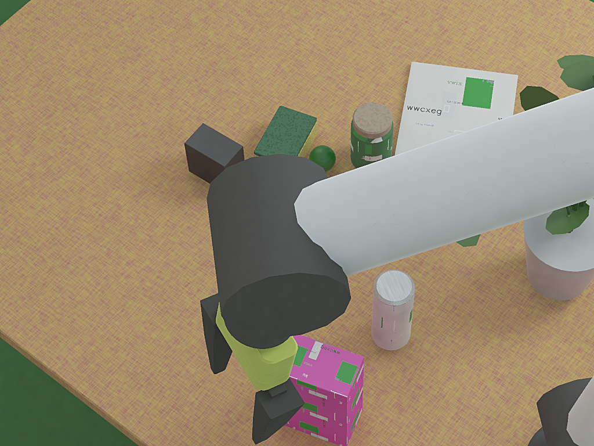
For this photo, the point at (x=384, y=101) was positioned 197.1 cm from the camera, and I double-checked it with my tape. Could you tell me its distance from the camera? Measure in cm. The point at (x=384, y=101) sits 197.1 cm from the camera.
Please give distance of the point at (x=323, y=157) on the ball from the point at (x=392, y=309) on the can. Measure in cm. Between the point at (x=323, y=157) on the ball and the point at (x=392, y=309) on the can, the distance is 32 cm.
